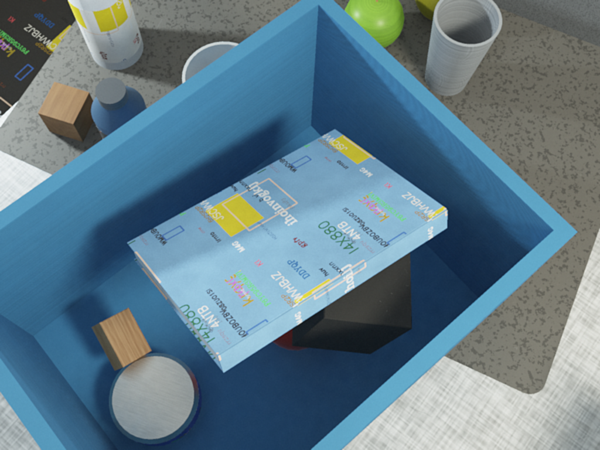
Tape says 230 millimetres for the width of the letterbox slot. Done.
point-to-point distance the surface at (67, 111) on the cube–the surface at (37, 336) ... 241 millimetres
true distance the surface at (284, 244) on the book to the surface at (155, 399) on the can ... 226 millimetres
